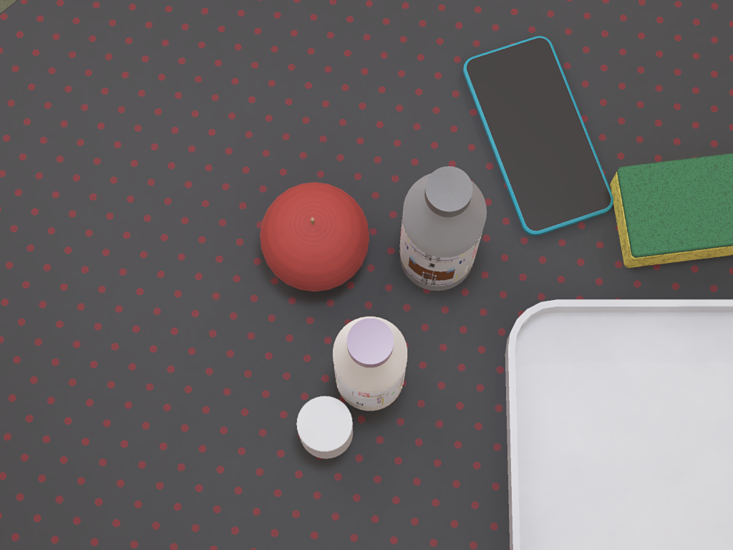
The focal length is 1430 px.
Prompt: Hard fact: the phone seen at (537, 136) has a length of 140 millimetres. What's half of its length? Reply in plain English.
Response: That would be 70 millimetres.

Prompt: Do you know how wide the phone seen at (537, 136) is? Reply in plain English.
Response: The width across the phone seen at (537, 136) works out to 69 millimetres.

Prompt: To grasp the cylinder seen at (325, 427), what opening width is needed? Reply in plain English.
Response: The cylinder seen at (325, 427) has a width of 36 millimetres.

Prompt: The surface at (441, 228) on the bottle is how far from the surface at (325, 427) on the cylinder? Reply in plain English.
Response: From the surface at (325, 427) on the cylinder to the surface at (441, 228) on the bottle it is 159 millimetres.

